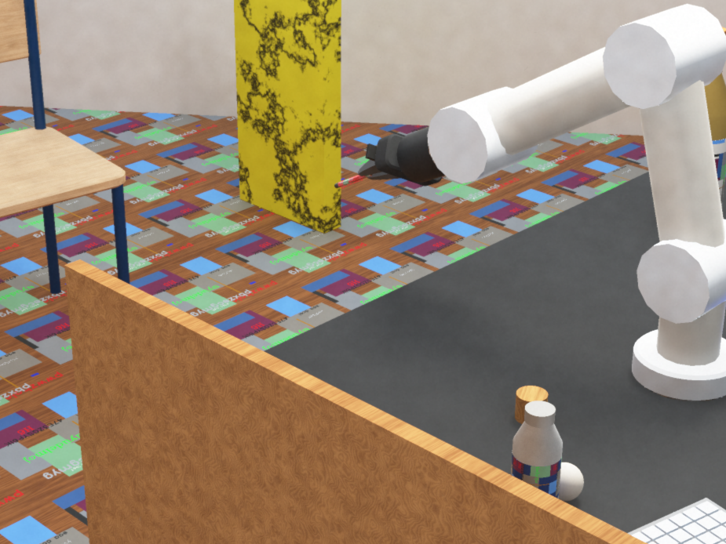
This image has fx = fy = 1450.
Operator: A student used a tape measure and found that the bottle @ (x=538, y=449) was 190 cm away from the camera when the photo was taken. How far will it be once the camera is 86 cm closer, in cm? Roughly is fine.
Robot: 104
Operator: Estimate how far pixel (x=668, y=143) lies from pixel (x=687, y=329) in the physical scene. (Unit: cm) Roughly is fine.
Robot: 30
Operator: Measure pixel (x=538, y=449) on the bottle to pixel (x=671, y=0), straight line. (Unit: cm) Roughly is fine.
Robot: 477
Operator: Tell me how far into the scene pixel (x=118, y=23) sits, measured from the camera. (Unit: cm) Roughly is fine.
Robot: 665
